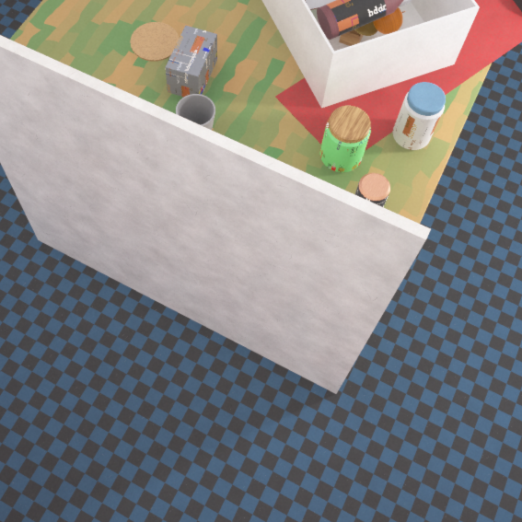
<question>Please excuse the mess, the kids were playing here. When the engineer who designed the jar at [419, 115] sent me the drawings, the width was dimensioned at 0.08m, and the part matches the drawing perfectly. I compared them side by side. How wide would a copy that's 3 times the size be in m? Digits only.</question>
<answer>0.24</answer>
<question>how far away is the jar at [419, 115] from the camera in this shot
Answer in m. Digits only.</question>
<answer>1.61</answer>
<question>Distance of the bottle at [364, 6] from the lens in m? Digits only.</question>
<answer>1.65</answer>
